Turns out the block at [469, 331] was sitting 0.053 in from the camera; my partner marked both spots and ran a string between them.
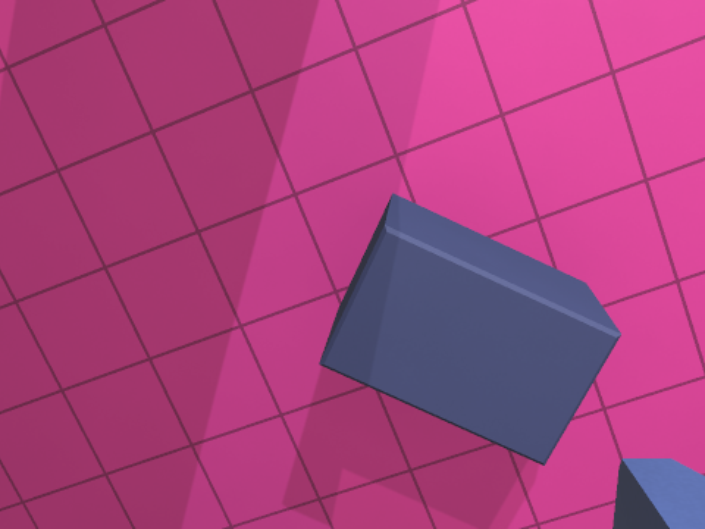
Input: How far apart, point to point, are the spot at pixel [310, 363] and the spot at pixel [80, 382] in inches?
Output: Approximately 2.9 in.
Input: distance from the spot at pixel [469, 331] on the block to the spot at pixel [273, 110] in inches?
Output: Approximately 3.3 in.
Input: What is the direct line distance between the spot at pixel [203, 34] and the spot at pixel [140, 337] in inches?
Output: Approximately 3.6 in.
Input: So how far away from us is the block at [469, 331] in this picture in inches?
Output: 0.053 in can't be right. It looks like about 7.2 in.
